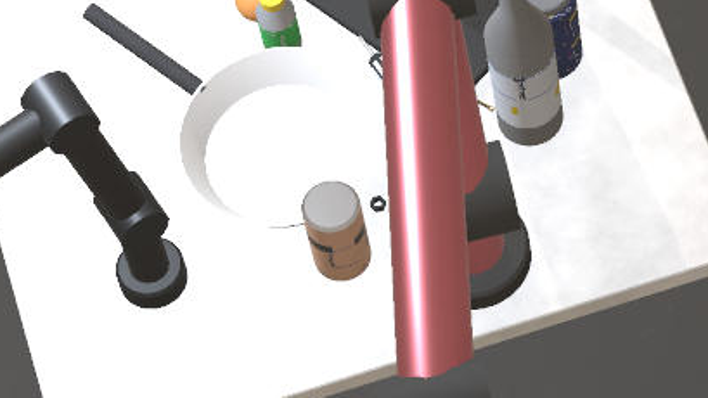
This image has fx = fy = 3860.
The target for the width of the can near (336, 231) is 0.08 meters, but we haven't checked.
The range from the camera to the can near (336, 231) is 4.27 meters.
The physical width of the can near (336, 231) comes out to 0.06 meters.
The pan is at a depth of 4.49 meters.
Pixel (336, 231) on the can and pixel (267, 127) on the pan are 0.26 meters apart.
